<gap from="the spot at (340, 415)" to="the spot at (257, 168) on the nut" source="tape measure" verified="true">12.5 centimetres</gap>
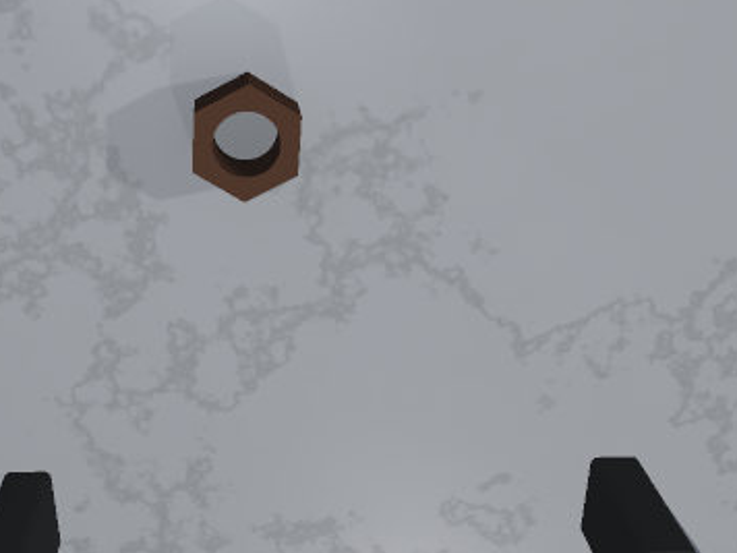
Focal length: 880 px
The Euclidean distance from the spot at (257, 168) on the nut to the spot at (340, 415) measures 12.5 centimetres.
